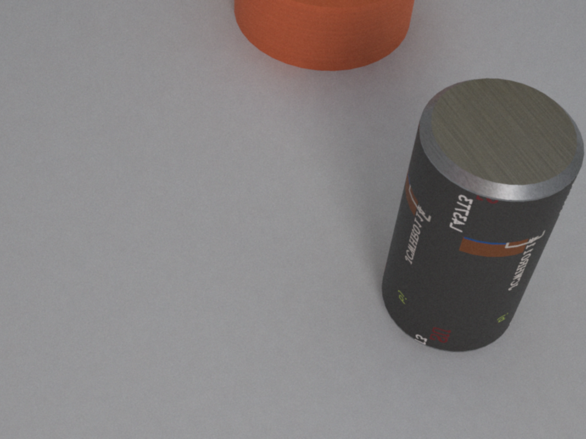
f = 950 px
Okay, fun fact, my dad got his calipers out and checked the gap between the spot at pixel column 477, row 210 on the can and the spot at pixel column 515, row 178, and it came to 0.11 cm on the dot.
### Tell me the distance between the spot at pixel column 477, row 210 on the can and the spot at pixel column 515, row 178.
0.11 cm can't be right. It looks like about 1.9 cm.

